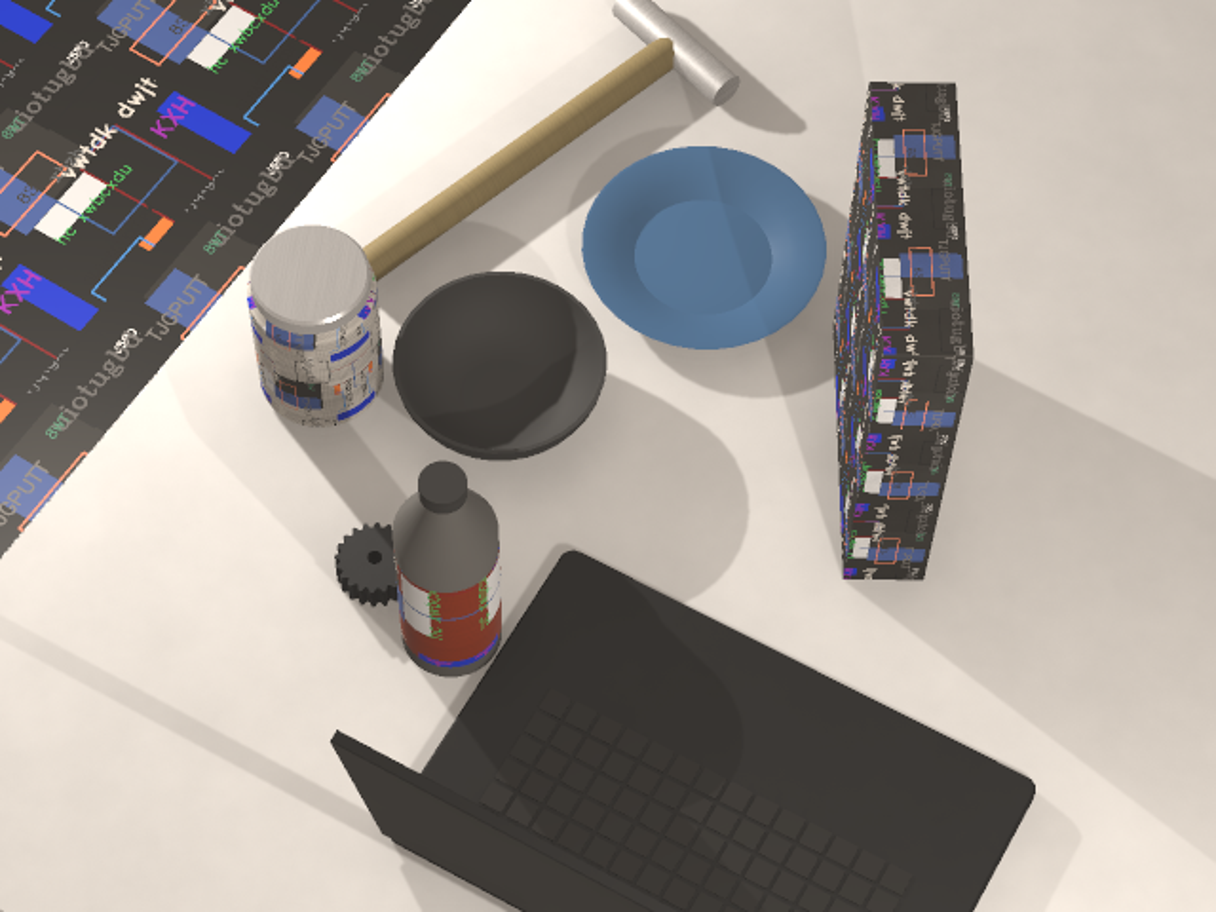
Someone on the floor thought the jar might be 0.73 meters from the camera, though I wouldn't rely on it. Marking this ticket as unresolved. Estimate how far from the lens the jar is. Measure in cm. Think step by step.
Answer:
Actual size ~ 8.3 cm
Endpoints: (254, 334), (378, 317)
Apparent size = sqrt((378 - 254)**2 + (334 - 317)**2) = 125 px
Focal length ~ 3080 px
Depth = focal length * actual size / apparent size = 3080 * 8.3 / 125 = 204.5 cm
